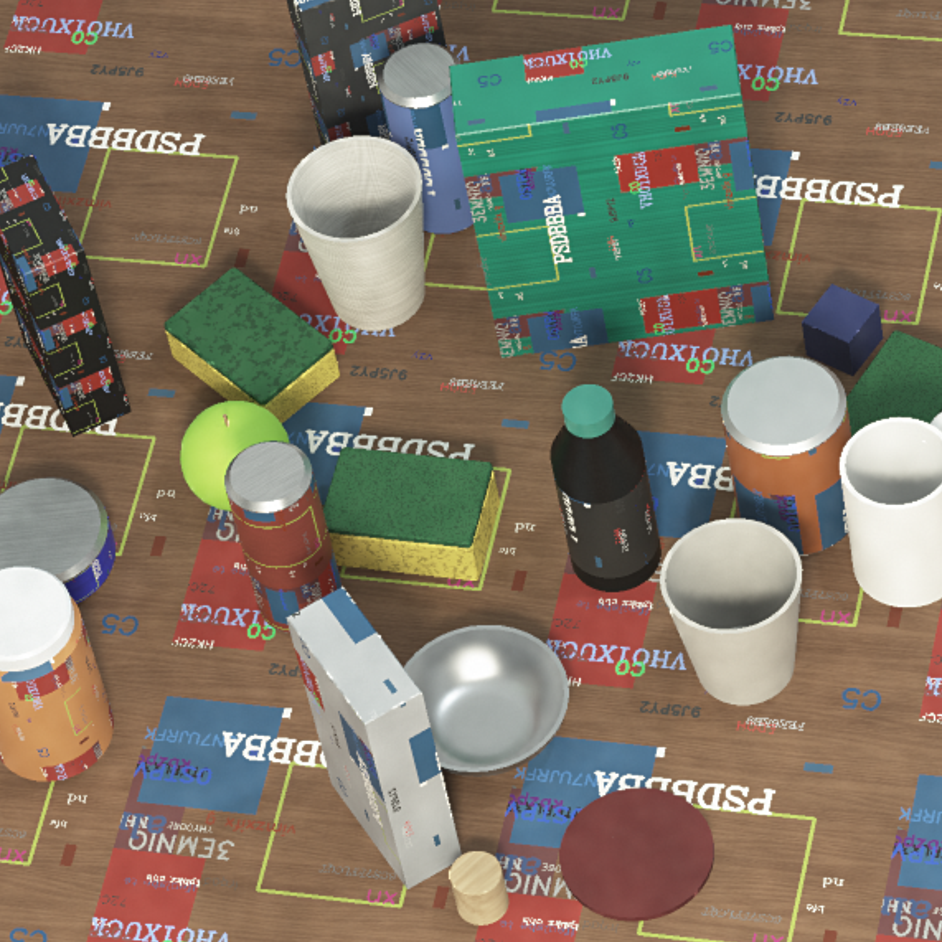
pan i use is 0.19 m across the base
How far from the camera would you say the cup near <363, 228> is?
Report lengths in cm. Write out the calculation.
Actual span ≈ 12.2 cm
Opposite edges: (352, 138), (360, 329)
Span in pixels = √((360 − 352)² + (329 − 138)²) = 191 px
Focal length ≈ 5760 px
Distance from the camera = focal length × actual span ÷ span in pixels = 5760 × 12.2 ÷ 191 = 367.9 cm
